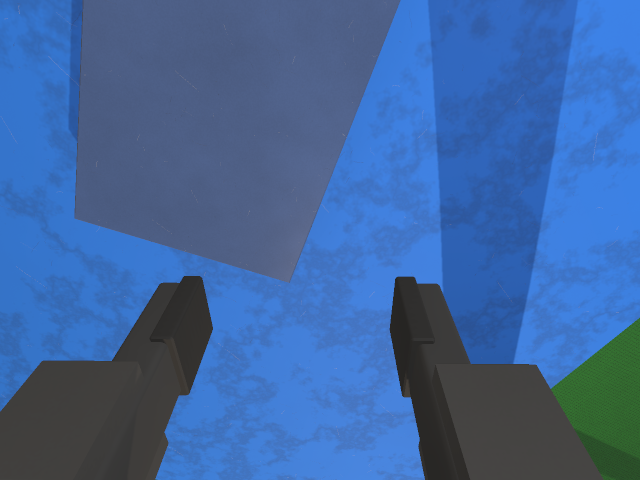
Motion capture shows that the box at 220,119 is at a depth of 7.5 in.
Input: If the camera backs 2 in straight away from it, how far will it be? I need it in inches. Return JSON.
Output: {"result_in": 9.5}
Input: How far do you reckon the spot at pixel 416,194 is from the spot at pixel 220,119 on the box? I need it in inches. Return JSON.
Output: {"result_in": 5.3}
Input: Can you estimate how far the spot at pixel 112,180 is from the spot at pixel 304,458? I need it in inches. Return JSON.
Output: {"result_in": 13.6}
